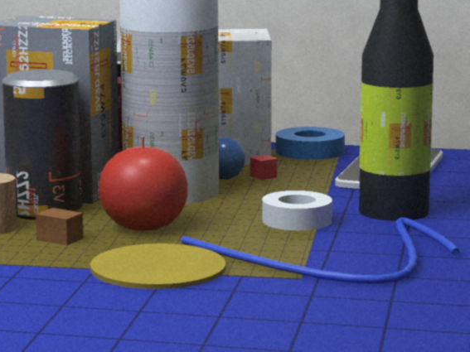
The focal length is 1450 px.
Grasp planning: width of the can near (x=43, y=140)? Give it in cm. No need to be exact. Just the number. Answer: 6
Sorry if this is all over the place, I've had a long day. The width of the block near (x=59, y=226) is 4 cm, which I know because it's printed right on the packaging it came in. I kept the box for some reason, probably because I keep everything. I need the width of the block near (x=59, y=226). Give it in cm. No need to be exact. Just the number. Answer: 4
